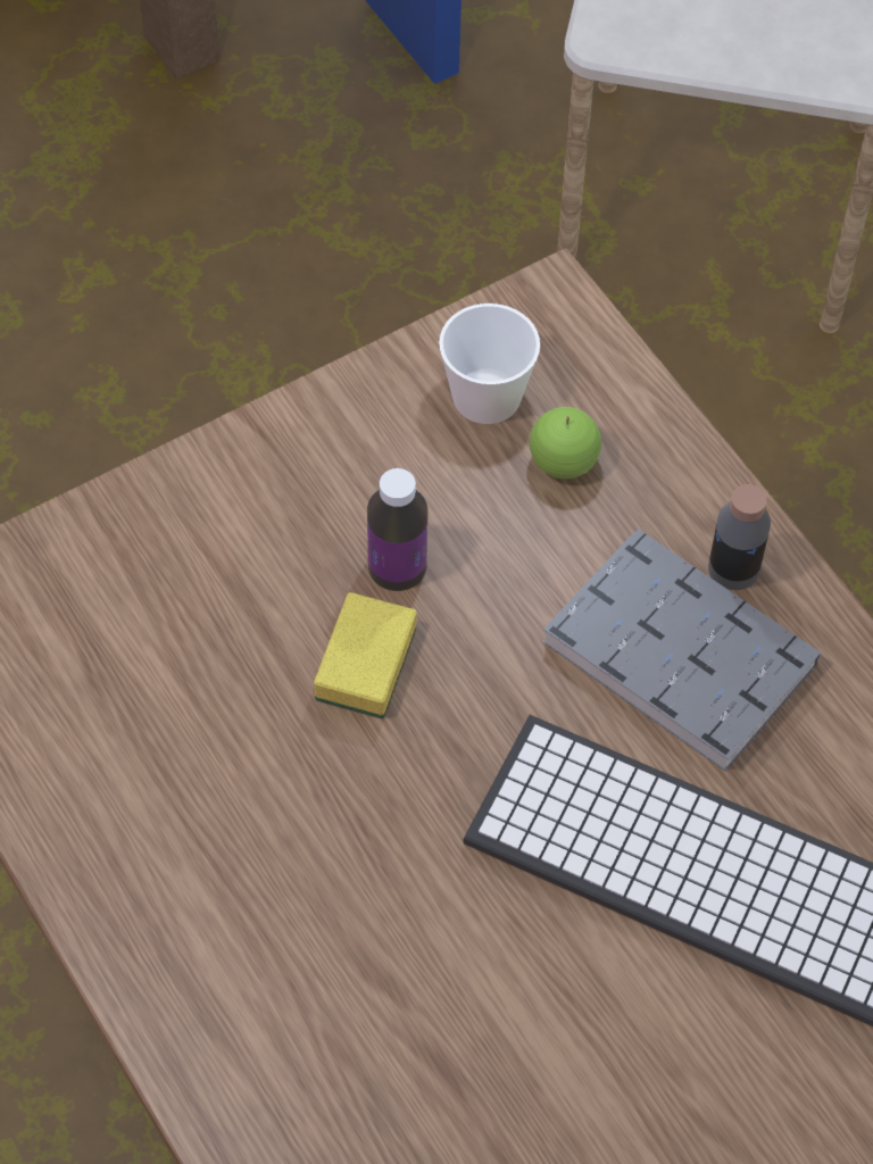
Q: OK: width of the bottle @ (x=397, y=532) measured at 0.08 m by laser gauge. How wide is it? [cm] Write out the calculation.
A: True span = 8.0 cm (from the question)
No estimate is needed, so the answer is 8.0 cm.
